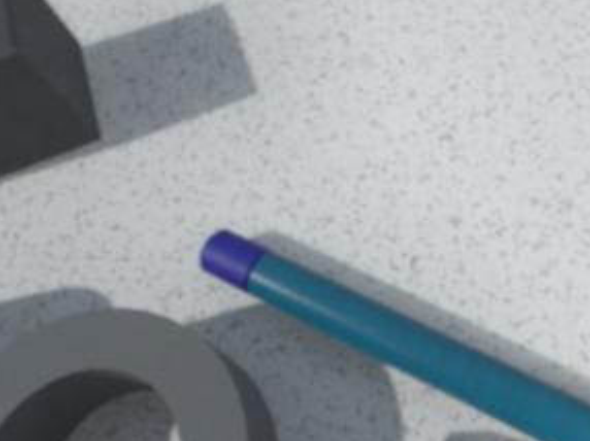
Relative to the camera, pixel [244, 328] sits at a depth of 12.6 centimeters.
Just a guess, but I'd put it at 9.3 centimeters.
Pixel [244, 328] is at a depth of 12.6 centimeters.
